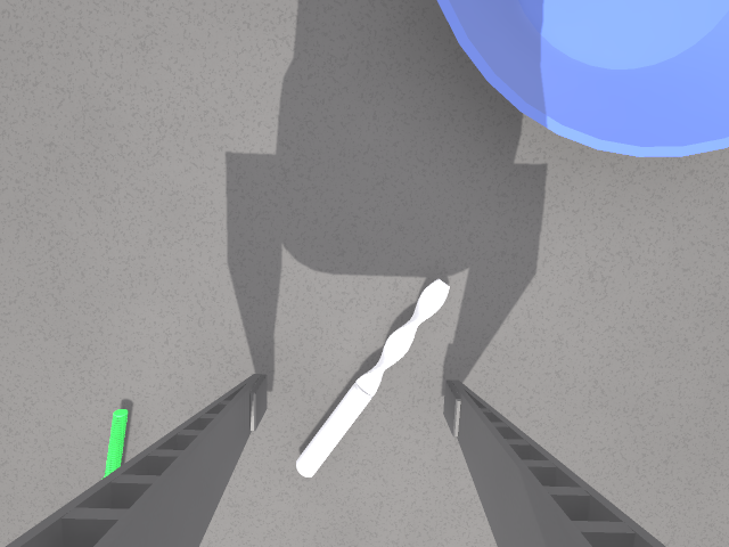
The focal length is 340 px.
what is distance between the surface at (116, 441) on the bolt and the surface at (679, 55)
about 9.9 inches

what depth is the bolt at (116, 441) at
about 5.2 inches

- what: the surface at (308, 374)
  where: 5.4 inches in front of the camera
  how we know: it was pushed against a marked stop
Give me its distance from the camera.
5.4 inches

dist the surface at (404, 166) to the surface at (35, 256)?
about 5.7 inches

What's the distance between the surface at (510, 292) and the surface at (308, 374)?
about 3.5 inches

